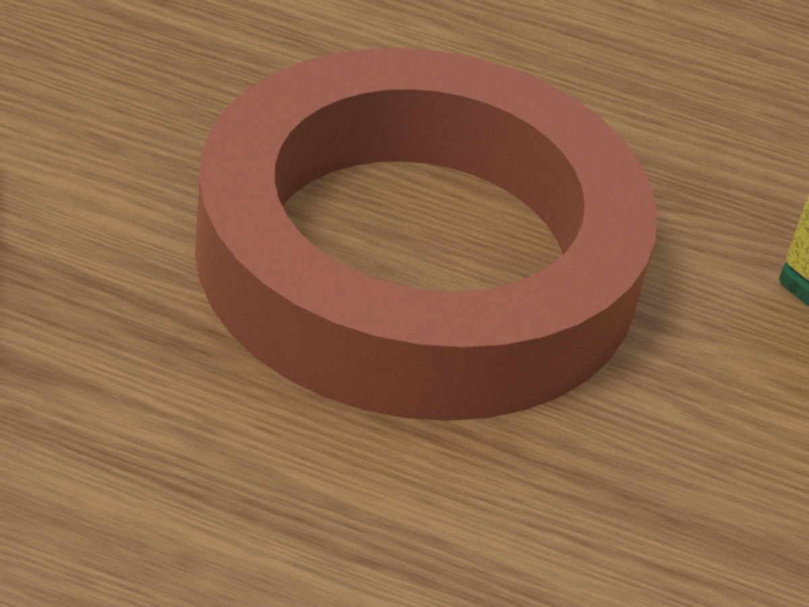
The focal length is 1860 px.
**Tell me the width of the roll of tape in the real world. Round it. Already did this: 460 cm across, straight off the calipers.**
That 460 cm doesn't fit this picture. I'd estimate 11 cm.

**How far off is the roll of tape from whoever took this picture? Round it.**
42 cm

